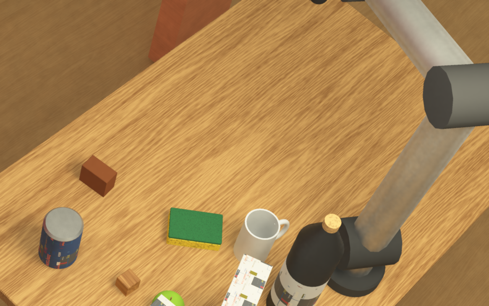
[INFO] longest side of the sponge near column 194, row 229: 0.11 metres
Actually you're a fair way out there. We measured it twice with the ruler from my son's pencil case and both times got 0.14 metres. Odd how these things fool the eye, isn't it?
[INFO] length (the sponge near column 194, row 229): 0.14 metres
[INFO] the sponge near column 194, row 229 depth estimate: 3.04 metres
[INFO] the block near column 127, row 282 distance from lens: 2.91 metres
